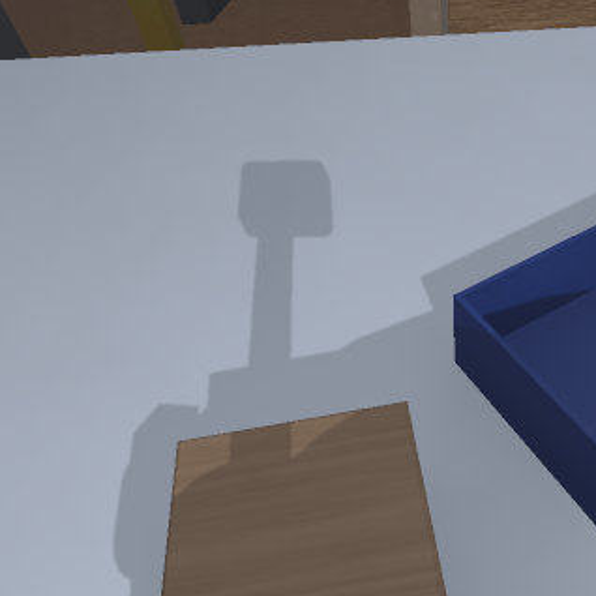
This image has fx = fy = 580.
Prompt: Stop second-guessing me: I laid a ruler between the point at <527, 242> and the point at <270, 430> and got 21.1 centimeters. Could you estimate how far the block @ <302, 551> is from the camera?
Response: 16.9 centimeters from the camera.

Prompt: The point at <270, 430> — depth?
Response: 20.4 centimeters.

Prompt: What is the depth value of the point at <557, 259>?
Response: That's 26.3 centimeters.

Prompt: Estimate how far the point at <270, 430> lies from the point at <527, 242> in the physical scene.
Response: 21.1 centimeters, going by the figure you gave.

